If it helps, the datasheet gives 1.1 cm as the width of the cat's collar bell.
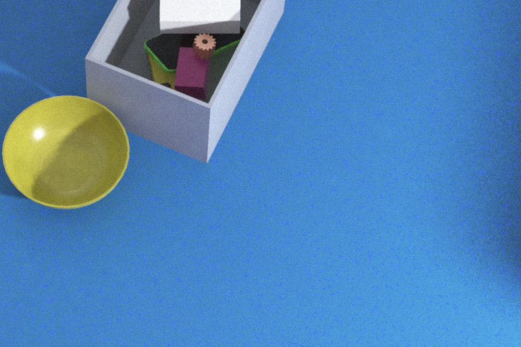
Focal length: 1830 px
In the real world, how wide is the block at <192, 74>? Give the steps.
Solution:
Depth ≈ 273.4 cm
Edges: (177, 70), (208, 75)
Apparent size = √((208 - 177)² + (75 - 70)²) = 31 px
True size = depth × apparent size / focal length = 273.4 × 31 / 1830 = 4.6 cm
